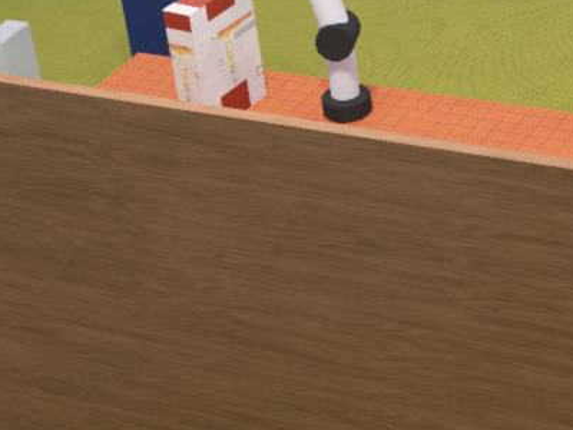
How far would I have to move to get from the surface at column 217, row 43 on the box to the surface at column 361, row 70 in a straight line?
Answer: 1.64 metres.
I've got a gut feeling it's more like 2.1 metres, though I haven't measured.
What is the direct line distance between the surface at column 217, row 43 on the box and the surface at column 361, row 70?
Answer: 1.64 metres.
